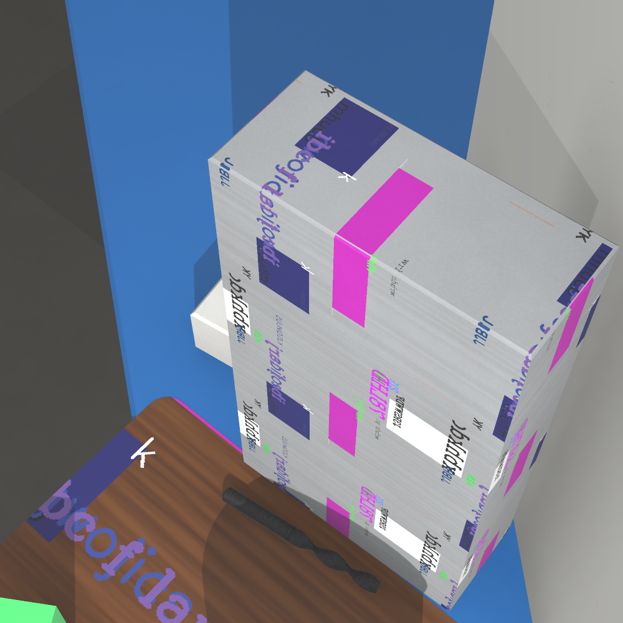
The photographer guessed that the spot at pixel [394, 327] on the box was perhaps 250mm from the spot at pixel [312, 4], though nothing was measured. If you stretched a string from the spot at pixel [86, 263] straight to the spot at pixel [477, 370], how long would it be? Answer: approximately 1115mm
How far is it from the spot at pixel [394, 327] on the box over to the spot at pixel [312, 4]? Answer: approximately 329mm
